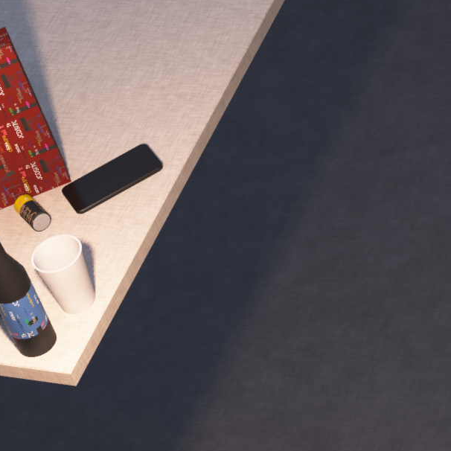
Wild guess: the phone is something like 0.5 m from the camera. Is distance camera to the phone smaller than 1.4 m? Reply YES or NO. NO
